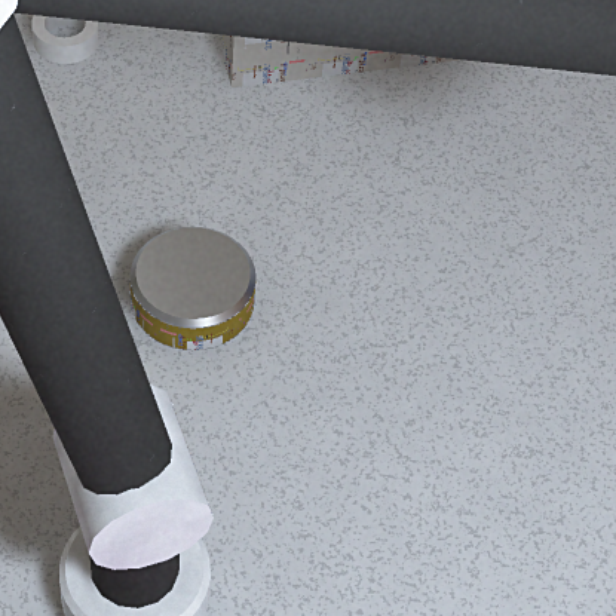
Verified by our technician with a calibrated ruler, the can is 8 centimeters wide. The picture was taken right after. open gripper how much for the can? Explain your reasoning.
Actual size ≈ 8.0 cm (as stated)
There's nothing to calculate: the width is 8.0 cm.
